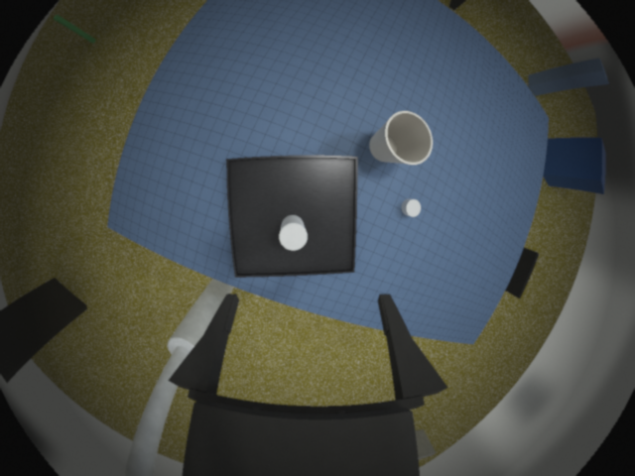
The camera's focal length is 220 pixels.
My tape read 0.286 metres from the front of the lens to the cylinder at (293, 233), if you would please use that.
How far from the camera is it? 0.286 metres
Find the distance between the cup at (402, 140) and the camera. 0.333 metres
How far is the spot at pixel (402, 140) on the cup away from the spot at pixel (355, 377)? 1.426 metres
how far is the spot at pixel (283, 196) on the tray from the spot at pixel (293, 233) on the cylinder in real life 0.095 metres
